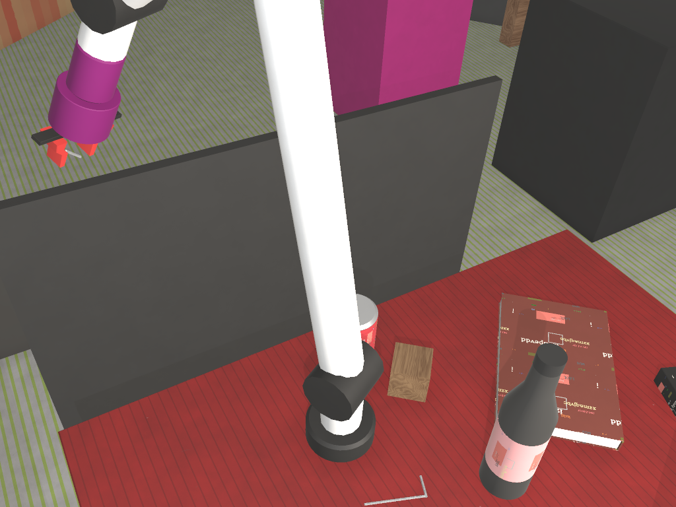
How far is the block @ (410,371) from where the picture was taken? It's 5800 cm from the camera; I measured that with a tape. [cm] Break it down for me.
5800 cm can't be right, so I'll go by the picture.
Physical size: about 5.0 cm
Endpoints: (391, 369), (430, 375)
Size in pixels = sqrt((430 - 391)^2 + (375 - 369)^2) = 39 px
Focal length: about 650 px
Distance = focal length * physical size / size in pixels = 650 * 5.0 / 39 = 83.3 cm
